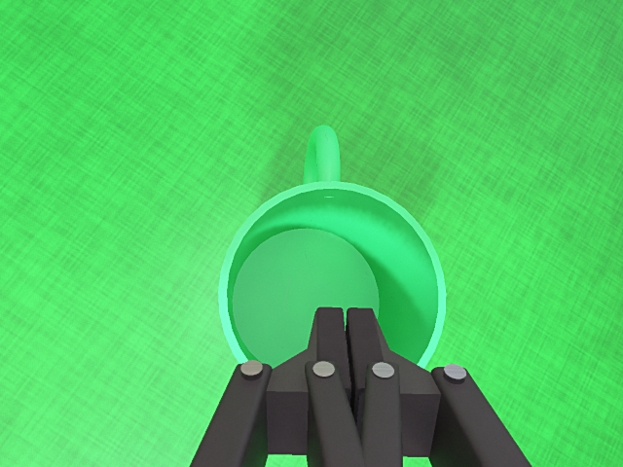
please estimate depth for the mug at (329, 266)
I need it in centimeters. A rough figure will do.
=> 25
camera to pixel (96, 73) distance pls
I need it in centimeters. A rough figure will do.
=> 26
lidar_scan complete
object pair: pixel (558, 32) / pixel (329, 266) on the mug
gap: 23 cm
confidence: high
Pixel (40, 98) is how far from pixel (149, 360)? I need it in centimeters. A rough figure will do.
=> 16
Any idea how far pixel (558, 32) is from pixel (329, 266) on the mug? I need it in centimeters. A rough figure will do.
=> 23
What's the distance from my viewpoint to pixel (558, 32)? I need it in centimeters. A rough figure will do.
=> 31
